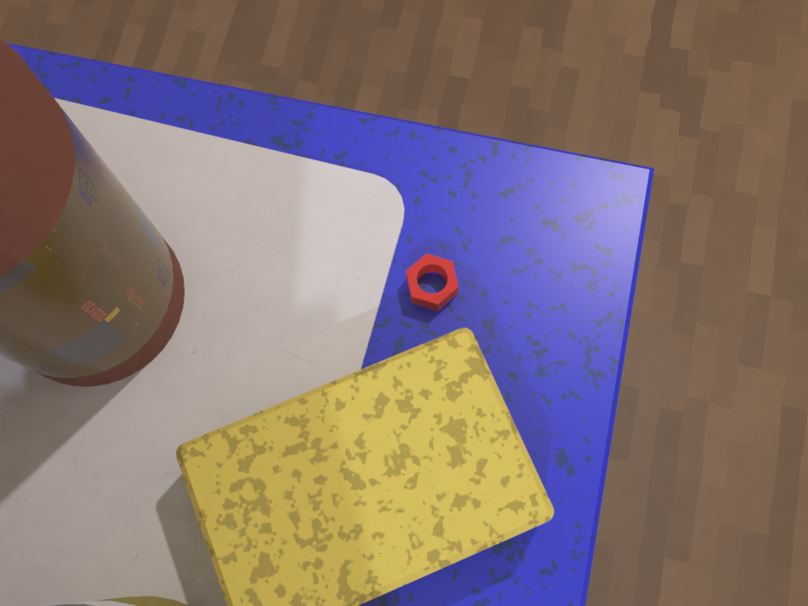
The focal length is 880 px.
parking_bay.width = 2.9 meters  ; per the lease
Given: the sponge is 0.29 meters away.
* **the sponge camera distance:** 0.29 meters
